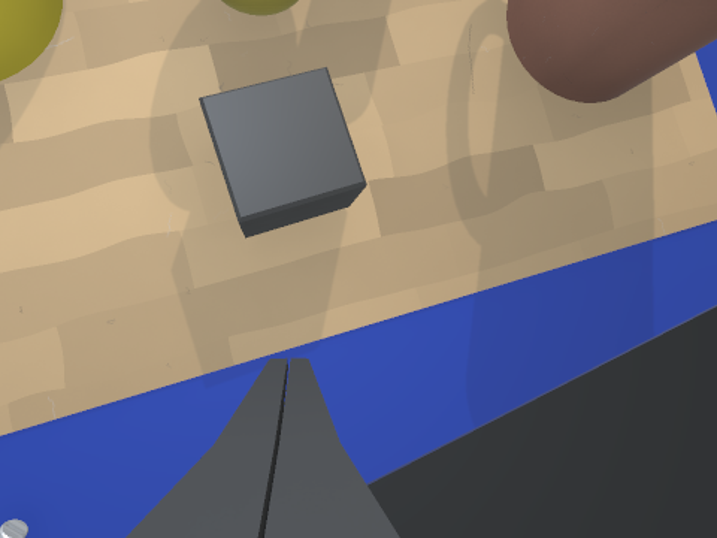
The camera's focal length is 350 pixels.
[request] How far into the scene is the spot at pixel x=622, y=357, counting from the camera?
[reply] 116.4 cm
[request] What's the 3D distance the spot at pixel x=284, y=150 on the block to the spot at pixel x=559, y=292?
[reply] 15 cm
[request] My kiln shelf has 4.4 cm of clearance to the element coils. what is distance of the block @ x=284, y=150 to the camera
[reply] 12.5 cm
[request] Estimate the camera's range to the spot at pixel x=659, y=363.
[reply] 119.3 cm
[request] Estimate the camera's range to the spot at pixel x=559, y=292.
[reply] 18.9 cm
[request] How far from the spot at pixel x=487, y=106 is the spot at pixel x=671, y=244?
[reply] 12 cm
